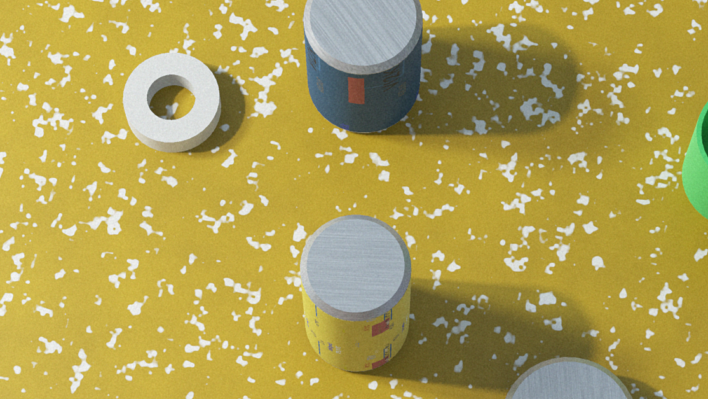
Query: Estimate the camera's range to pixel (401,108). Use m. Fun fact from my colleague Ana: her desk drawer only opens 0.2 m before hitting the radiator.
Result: 1.56 m or so.
